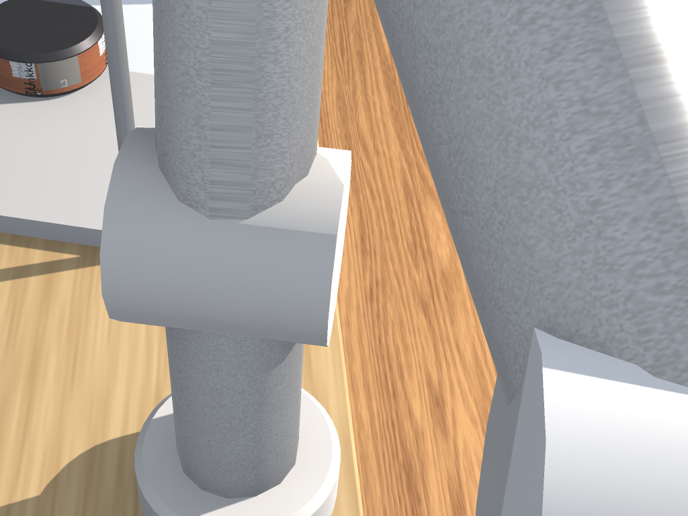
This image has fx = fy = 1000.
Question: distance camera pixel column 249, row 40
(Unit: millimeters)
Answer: The depth is 302 millimeters.

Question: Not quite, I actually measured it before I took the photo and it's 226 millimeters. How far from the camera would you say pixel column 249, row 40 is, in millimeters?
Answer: You said it's 226 millimeters.

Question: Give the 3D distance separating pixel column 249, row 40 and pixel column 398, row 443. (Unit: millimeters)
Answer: It comes to 807 millimeters.

